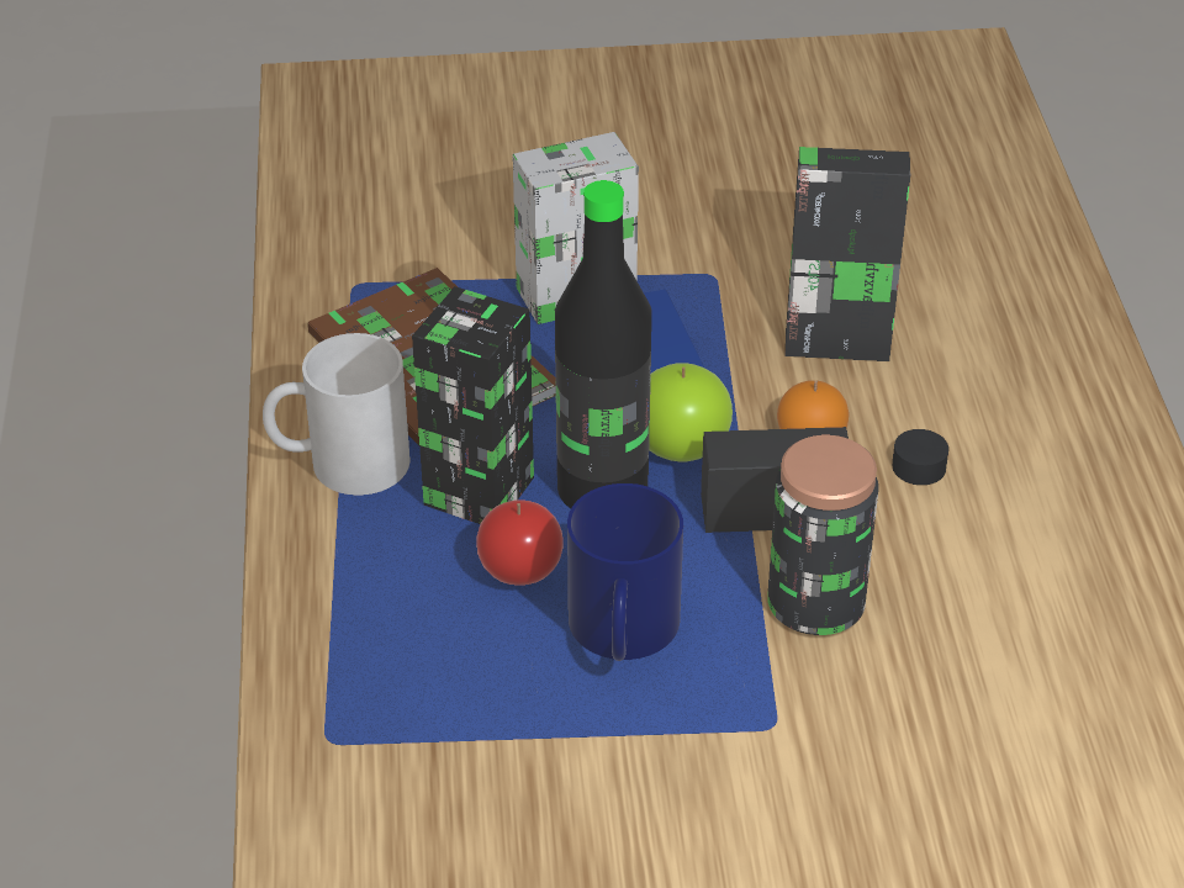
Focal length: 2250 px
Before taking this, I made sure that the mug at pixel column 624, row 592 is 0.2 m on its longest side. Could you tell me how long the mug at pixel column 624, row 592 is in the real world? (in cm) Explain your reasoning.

Physical size = 20.0 cm (given)
There's nothing to calculate: the length is 20.0 cm.
